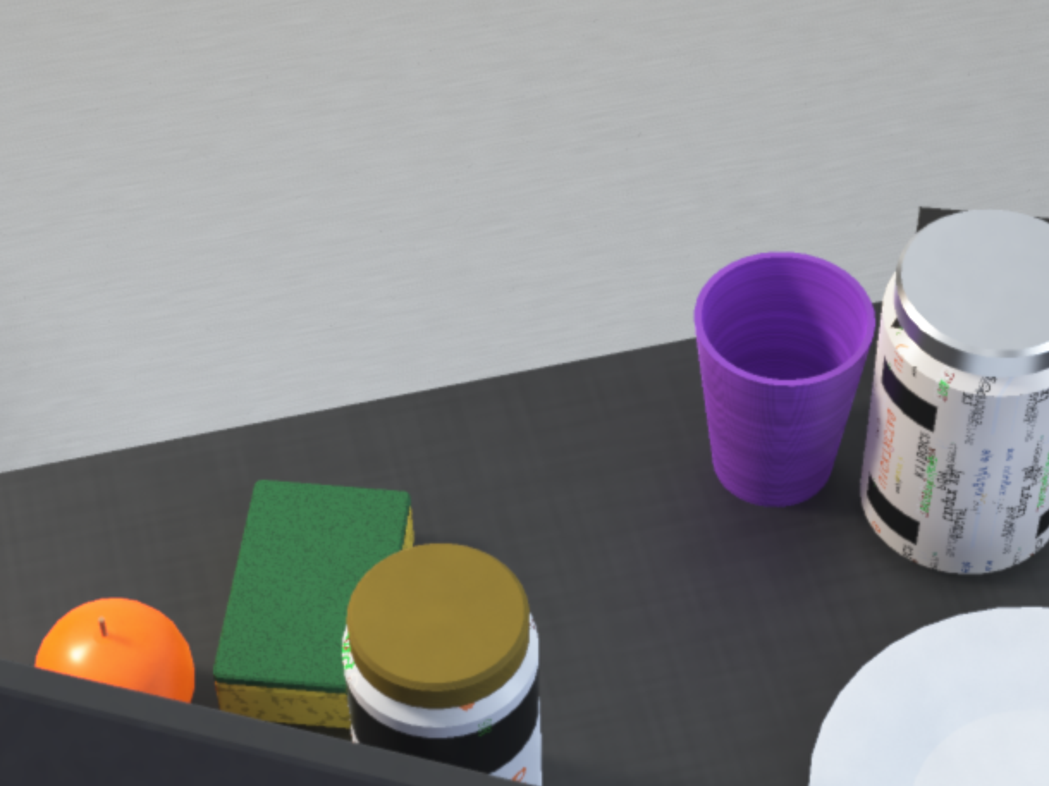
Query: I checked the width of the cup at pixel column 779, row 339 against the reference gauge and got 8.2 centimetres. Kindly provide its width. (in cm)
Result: 8.2
